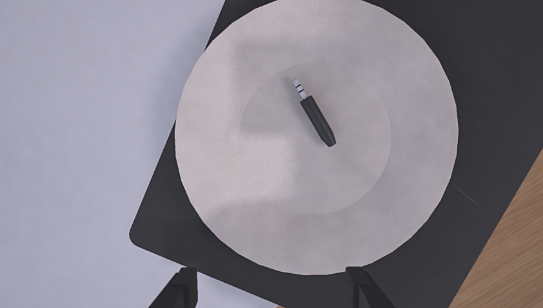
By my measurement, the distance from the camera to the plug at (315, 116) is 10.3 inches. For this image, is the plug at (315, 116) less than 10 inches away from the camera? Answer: no
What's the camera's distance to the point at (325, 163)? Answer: 10.9 inches
